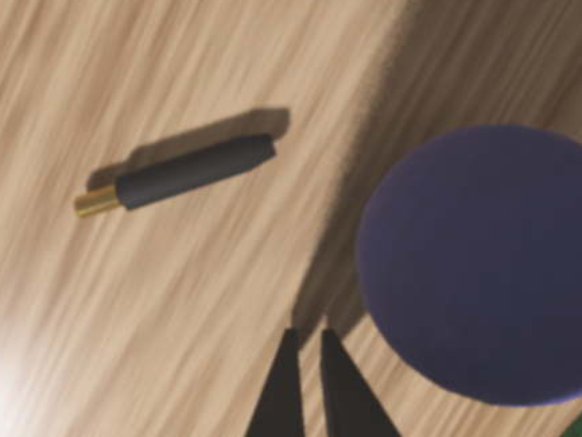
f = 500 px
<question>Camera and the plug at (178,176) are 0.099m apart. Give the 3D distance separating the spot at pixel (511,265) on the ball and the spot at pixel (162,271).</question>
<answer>0.072m</answer>
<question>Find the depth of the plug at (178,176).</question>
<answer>The camera is 0.099m from the plug at (178,176).</answer>
